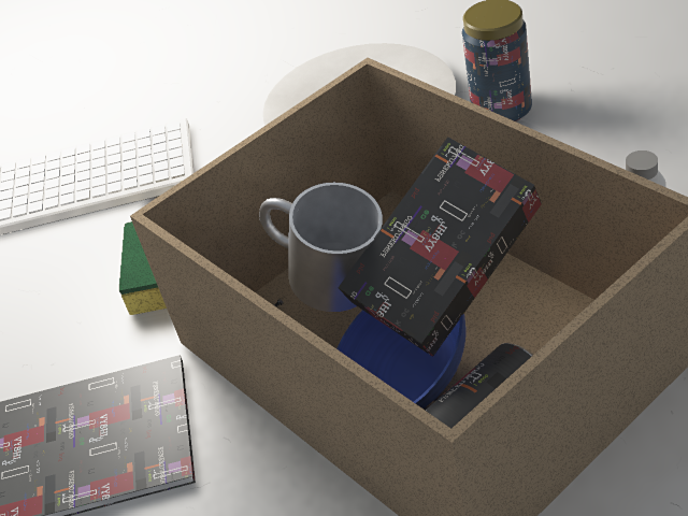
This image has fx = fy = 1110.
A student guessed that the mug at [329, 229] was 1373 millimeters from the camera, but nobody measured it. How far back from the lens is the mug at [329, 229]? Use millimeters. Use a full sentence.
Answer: The depth at the mug at [329, 229] is 1047 millimeters.
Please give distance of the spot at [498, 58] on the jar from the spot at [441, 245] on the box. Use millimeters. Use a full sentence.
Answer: Taking depth into account, the spot at [498, 58] on the jar and the spot at [441, 245] on the box are 362 millimeters apart.
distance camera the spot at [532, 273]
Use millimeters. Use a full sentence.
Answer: Along the camera's viewing axis, the spot at [532, 273] is 1099 millimeters out.
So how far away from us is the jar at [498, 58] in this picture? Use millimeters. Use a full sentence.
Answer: The z-distance from the camera to the jar at [498, 58] is 1223 millimeters.
